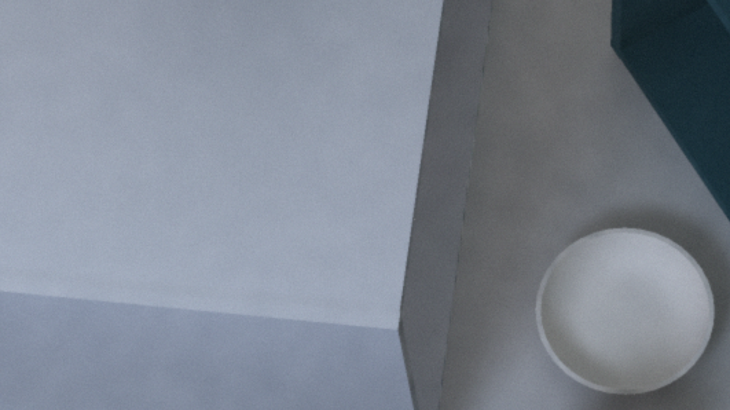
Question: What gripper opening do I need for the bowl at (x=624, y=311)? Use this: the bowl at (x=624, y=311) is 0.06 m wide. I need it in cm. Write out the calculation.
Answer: True span ≈ 6.0 cm, as given
Answer: 6.0 cm
